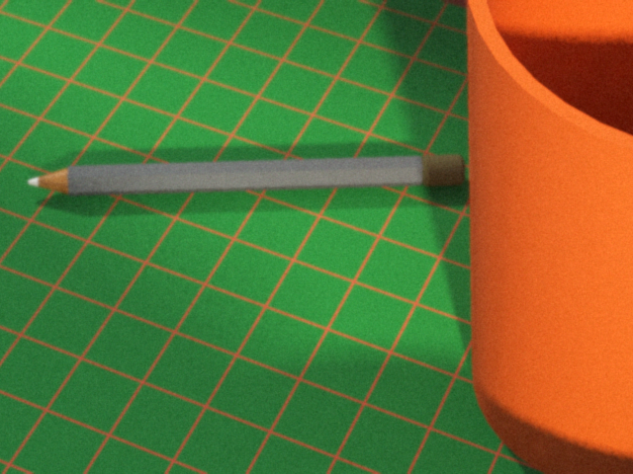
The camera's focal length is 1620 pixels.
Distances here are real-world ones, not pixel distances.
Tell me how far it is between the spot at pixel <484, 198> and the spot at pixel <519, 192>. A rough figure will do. About 2 centimeters.
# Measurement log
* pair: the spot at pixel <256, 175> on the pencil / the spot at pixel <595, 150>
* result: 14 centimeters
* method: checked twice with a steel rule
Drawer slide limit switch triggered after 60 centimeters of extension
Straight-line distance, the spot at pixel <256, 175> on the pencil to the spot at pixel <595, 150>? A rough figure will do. 14 centimeters.
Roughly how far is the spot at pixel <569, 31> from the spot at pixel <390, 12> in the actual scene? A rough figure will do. About 12 centimeters.
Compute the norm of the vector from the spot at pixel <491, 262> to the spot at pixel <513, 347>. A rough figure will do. About 2 centimeters.
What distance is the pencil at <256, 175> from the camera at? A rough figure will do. About 38 centimeters.
